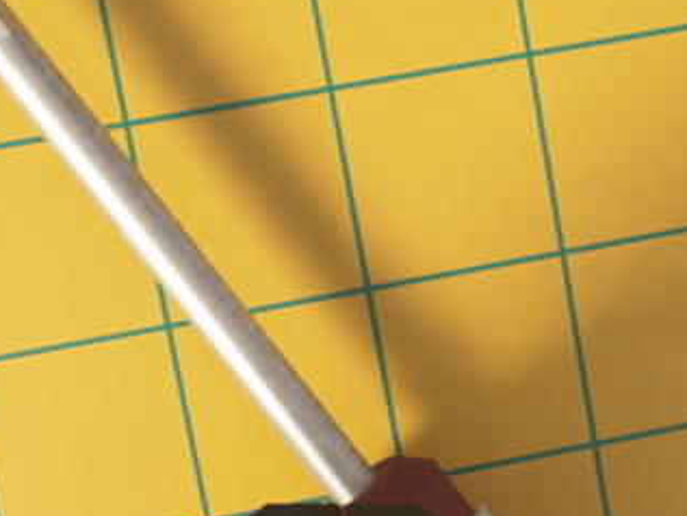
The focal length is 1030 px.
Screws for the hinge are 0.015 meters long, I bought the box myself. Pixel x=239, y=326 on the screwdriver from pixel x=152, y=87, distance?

About 0.031 meters.

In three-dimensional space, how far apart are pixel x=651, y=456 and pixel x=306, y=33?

Roughly 0.065 meters.

